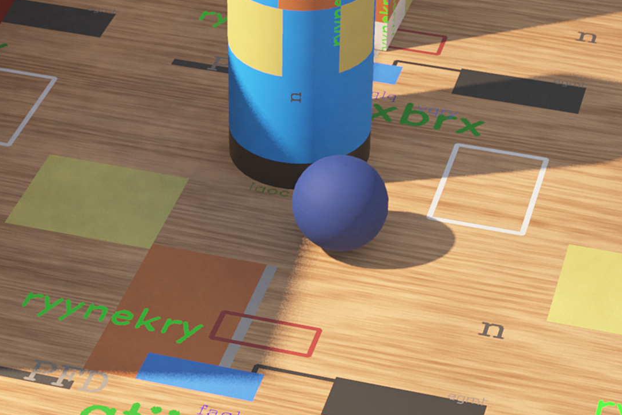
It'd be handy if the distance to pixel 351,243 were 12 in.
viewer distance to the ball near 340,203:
36 in.
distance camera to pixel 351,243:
36 in.
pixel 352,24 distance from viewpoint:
37 in.
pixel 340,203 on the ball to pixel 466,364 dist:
4 in.
